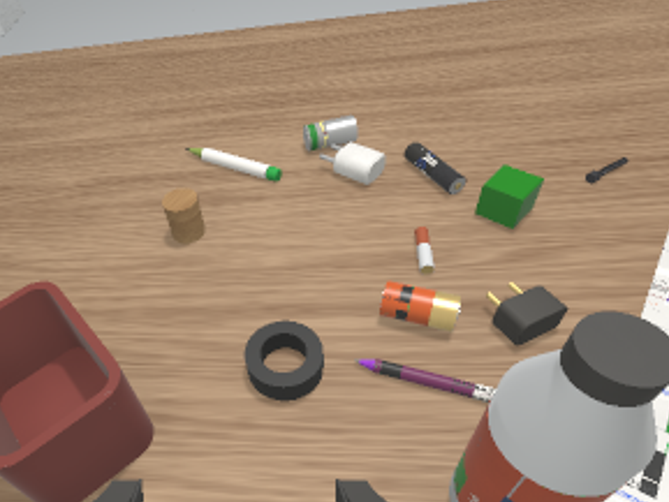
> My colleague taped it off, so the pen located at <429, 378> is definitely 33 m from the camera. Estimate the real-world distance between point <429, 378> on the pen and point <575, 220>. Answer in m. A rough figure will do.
That's roughly 0.21 m.
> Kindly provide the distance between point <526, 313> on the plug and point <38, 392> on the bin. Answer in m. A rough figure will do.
0.34 m
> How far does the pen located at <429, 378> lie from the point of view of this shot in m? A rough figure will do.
About 0.34 m, going by the photo. Is 33 m a typo?
